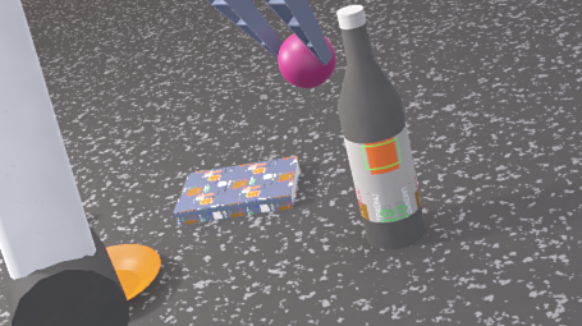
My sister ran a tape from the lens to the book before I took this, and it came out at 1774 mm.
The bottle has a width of 99 mm.
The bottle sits 1429 mm from the camera.
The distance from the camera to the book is 1774 mm.
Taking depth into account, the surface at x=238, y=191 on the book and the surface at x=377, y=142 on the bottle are 426 mm apart.
